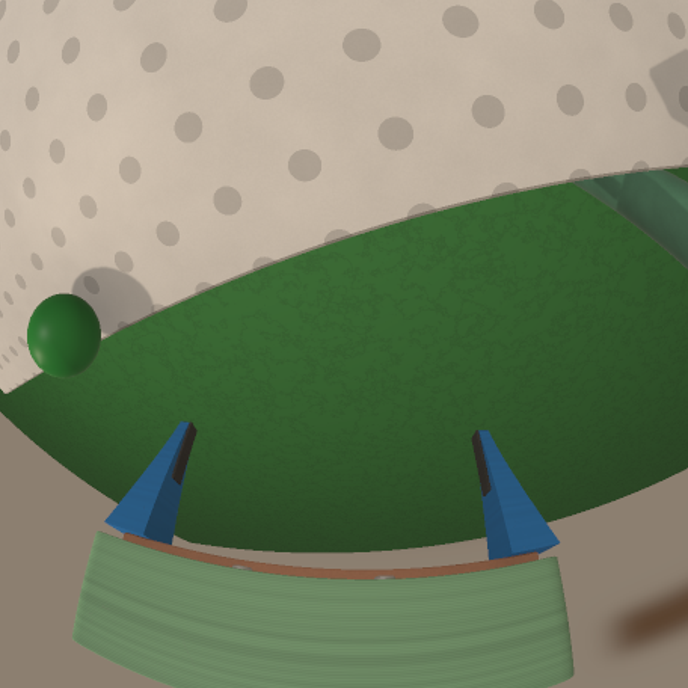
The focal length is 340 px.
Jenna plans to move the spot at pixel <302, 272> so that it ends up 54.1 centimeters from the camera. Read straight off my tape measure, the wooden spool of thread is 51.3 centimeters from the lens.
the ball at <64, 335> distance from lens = 11.6 centimeters
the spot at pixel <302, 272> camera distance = 112.7 centimeters
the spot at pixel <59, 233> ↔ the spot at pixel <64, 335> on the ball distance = 5 centimeters
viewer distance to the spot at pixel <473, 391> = 149.3 centimeters
